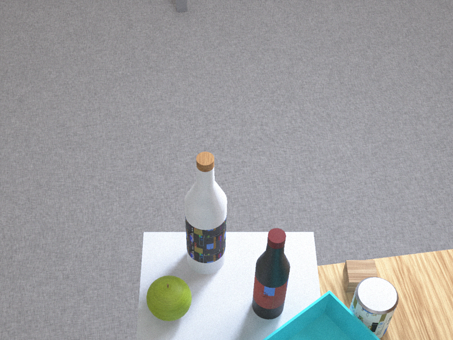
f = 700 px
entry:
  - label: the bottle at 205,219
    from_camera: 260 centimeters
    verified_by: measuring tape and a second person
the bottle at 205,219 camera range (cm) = 260
